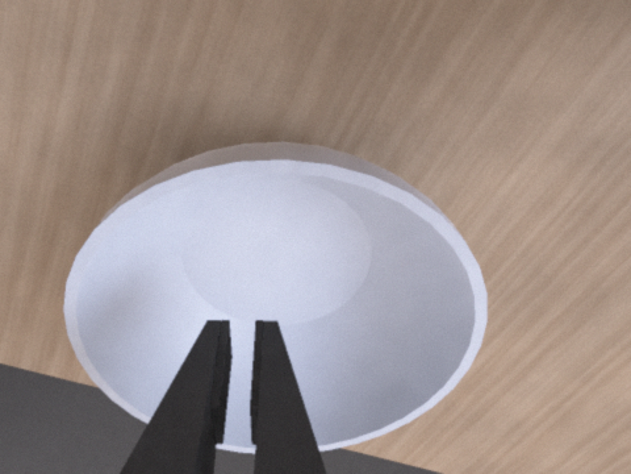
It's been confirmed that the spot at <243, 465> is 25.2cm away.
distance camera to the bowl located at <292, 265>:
17.5cm
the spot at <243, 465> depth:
25.2cm
